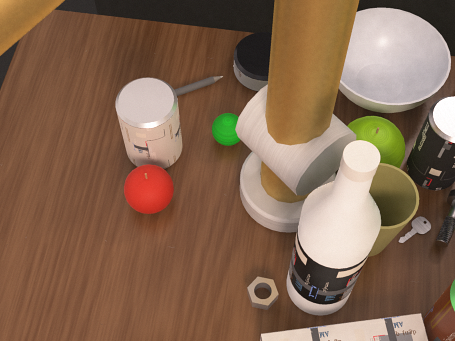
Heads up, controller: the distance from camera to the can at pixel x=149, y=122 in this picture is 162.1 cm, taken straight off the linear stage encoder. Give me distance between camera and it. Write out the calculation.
Distance = 162.1 cm, as given
No estimate is needed, so the answer is 162.1 cm.
